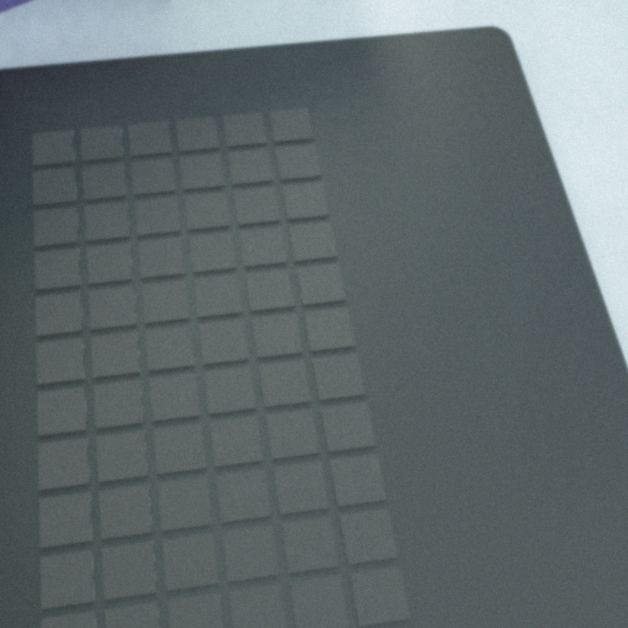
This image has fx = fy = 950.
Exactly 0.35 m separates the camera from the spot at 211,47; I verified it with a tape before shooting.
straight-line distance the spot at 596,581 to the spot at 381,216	0.13 m
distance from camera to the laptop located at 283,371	0.27 m
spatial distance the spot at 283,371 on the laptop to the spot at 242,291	0.03 m
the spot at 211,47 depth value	0.35 m
